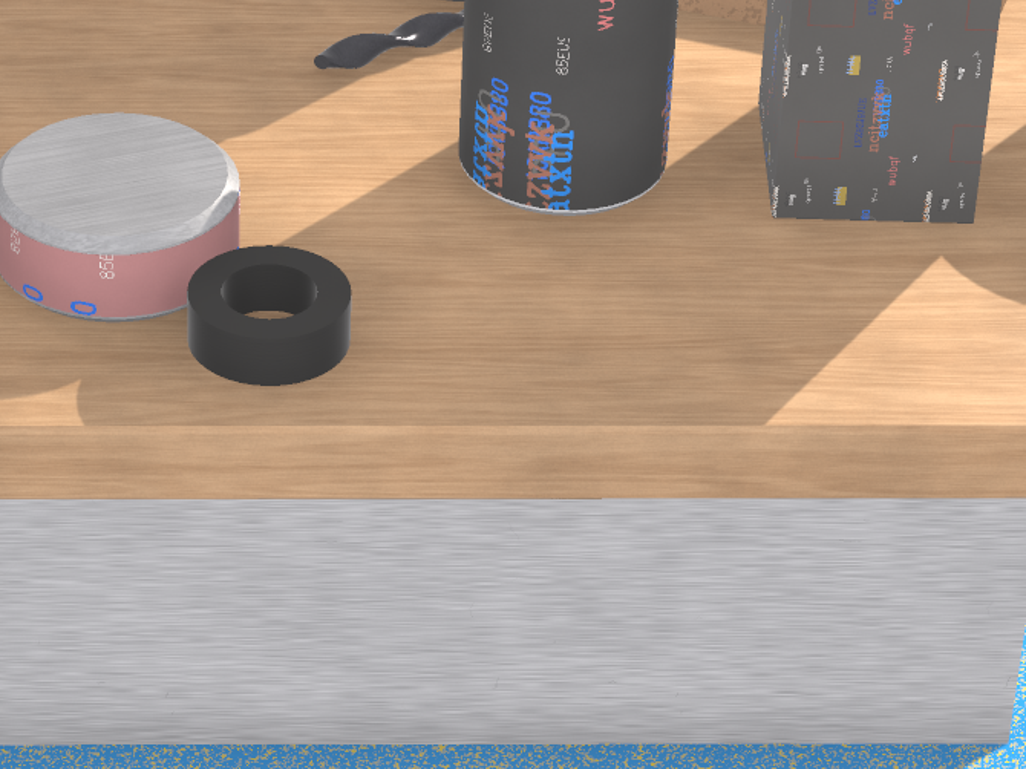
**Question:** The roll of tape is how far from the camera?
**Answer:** About 1.28 meters

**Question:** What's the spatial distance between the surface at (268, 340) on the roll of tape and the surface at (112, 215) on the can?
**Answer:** About 0.07 meters

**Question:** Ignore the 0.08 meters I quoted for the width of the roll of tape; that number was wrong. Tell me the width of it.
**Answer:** About 0.05 meters

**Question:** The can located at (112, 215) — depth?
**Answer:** About 1.31 meters

